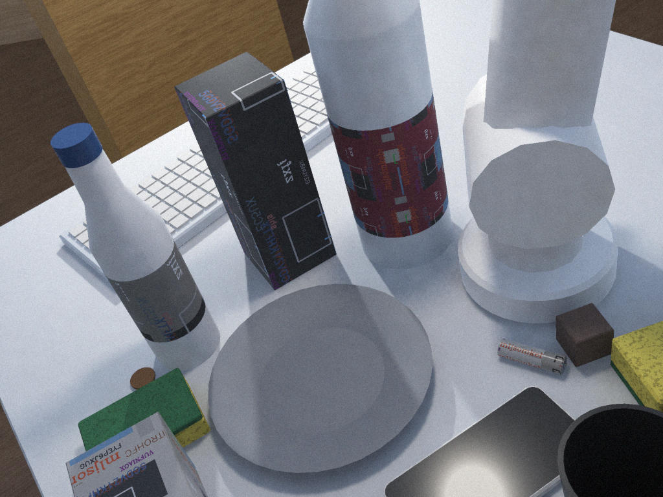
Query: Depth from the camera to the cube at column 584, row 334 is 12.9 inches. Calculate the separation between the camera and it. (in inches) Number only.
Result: 12.9
